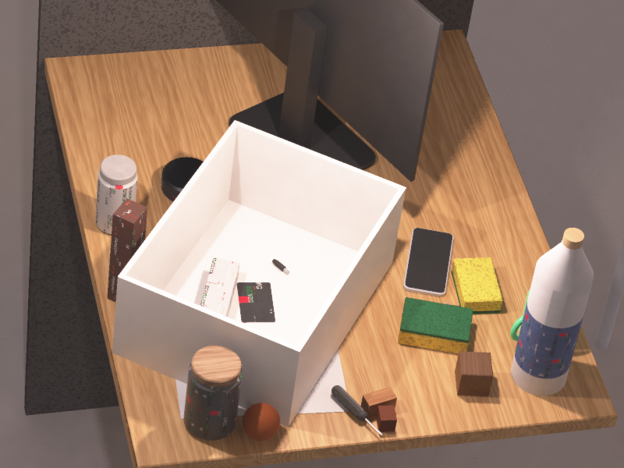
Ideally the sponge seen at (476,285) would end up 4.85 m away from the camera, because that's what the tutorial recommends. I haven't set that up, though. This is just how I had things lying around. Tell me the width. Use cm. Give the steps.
Distance from the camera ≈ 396.4 cm
Edges: (456, 291), (496, 281)
Apparent size = √((496 − 456)² + (291 − 281)²) = 41 px
Focal length ≈ 2490 px
Actual size = distance from the camera × apparent size ÷ focal length = 396.4 × 41 ÷ 2490 = 6.5 cm
